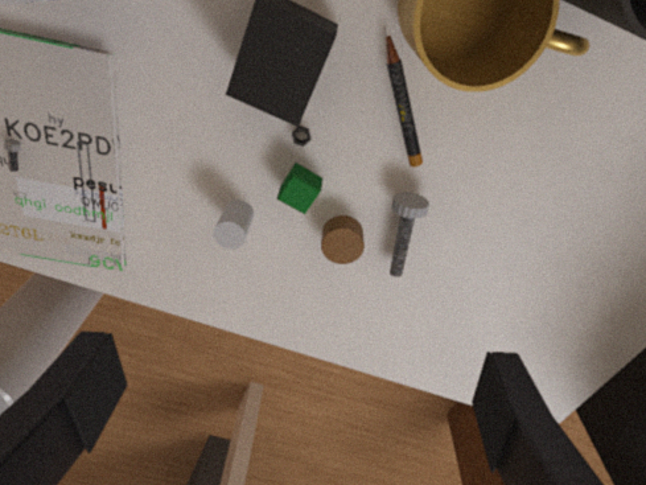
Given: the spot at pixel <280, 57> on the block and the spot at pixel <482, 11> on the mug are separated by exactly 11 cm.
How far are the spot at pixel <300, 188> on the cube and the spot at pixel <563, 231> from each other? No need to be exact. 18 cm
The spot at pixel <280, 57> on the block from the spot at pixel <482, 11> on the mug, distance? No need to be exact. 11 cm
